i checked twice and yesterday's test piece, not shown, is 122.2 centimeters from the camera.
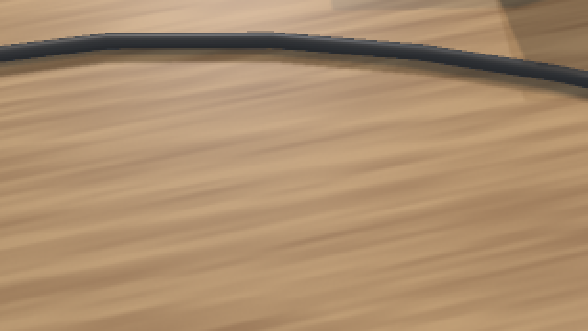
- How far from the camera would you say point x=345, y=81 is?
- Along the camera's viewing axis, point x=345, y=81 is 19.6 centimeters out.
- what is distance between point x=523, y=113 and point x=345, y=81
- Measured point to point, point x=523, y=113 and point x=345, y=81 are 4 centimeters apart.
